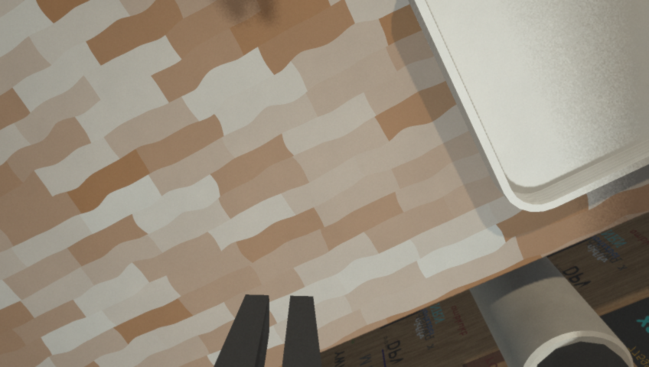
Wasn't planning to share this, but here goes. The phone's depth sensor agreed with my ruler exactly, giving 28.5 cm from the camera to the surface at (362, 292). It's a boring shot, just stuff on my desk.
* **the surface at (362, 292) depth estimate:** 28.5 cm
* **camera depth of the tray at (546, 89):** 24.1 cm
